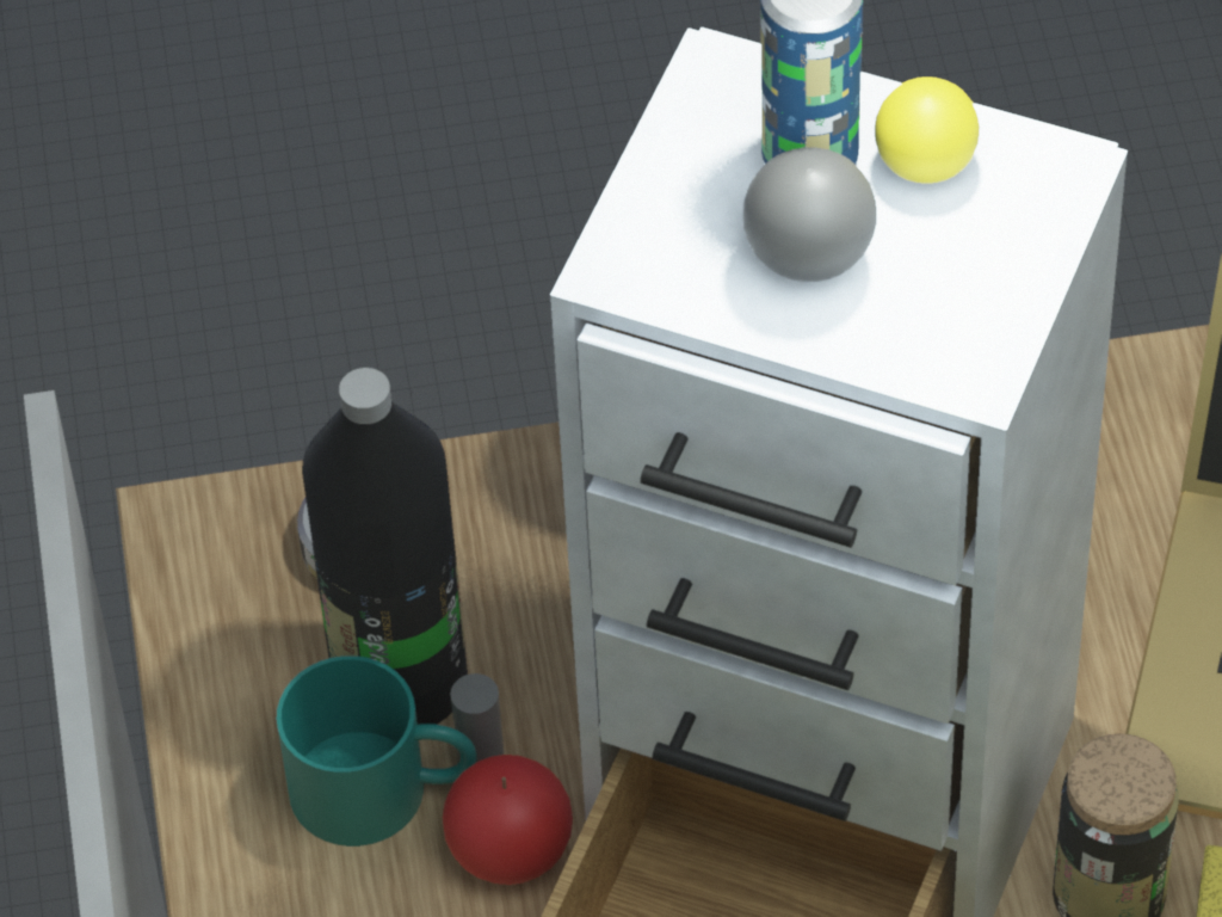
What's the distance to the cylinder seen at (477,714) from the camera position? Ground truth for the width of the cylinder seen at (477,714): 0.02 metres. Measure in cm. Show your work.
True size ≈ 2.0 cm (from the question)
Edges: (454, 720), (500, 715)
Size in the image = √((500 - 454)² + (720 - 715)²) = 46 px
Focal length ≈ 4520 px
Distance = focal length · true size / size in the image = 4520 · 2.0 / 46 = 196.5 cm
